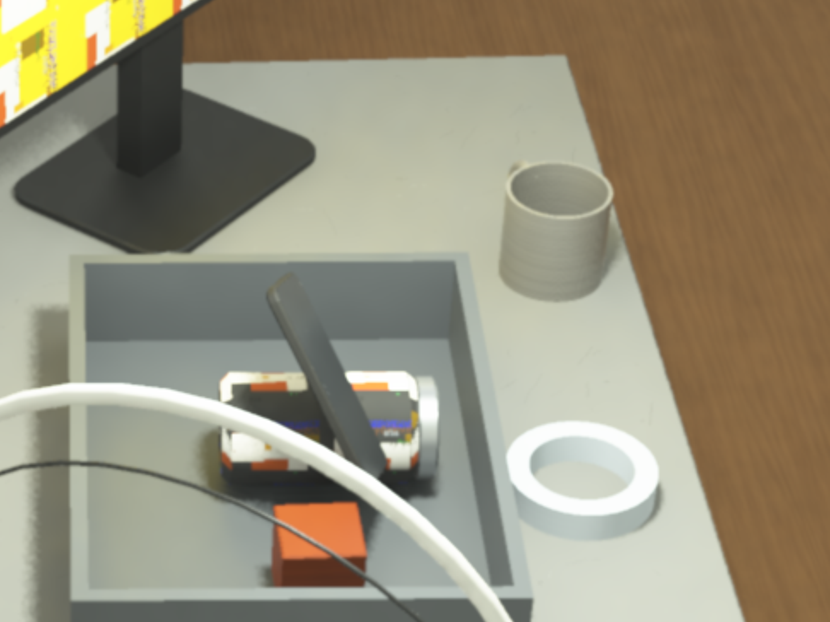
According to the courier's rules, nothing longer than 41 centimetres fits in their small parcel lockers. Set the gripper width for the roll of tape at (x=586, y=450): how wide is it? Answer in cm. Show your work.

Depth ≈ 217.9 cm
Opposite edges: (513, 481), (656, 481)
Size in pixels = 656 - 513 = 143 px
Focal length ≈ 3090 px
True size = depth · size in pixels / focal length = 217.9 · 143 / 3090 = 10.1 cm
